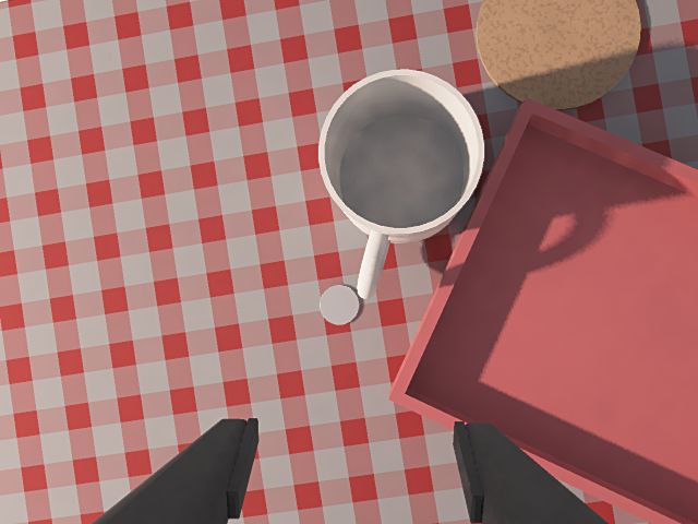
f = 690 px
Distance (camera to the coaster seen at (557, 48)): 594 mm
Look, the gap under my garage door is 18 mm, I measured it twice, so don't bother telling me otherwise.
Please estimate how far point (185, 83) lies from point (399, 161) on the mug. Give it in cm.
20.6 cm

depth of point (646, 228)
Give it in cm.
58.6 cm

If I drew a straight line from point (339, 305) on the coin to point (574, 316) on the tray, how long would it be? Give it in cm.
20 cm

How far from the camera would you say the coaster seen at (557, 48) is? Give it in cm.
59.4 cm

